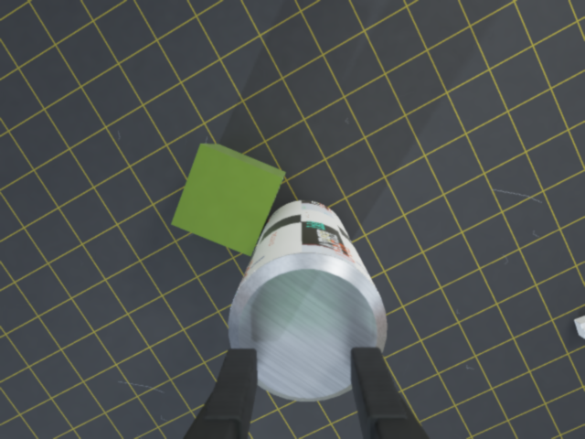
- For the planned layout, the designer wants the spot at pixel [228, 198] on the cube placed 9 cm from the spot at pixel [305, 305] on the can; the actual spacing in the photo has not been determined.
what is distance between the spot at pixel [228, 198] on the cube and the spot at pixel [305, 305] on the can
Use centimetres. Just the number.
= 9.9
